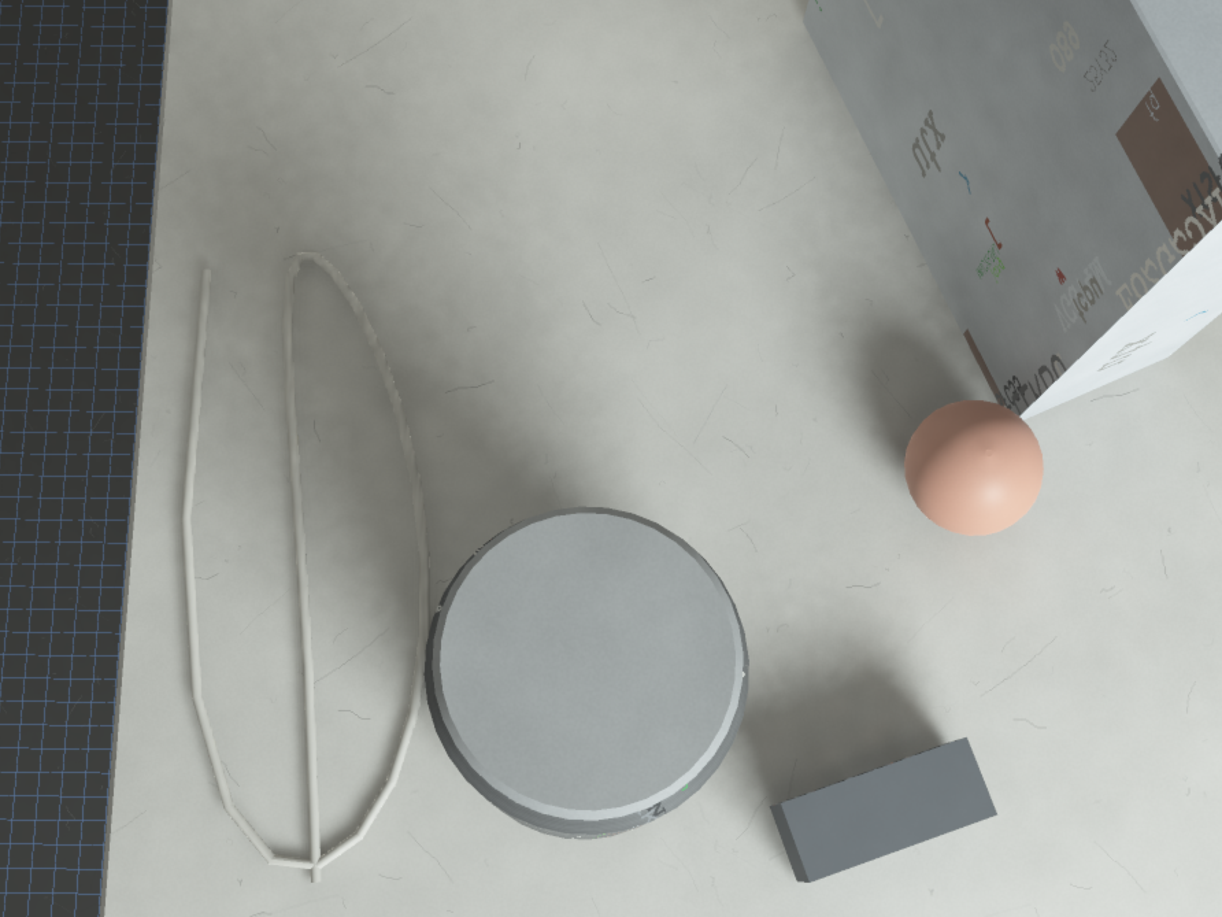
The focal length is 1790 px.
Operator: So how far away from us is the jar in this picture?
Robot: Approx. 43.1 cm
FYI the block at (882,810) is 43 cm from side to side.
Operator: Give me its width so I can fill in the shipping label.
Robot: Roughly 2.4 cm. The 43 cm figure must have the wrong number or unit.
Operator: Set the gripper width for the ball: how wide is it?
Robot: Approx. 4.2 cm
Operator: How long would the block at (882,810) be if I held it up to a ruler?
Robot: Approx. 6.2 cm
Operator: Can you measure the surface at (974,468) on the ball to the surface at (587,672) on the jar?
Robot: Approx. 17.1 cm
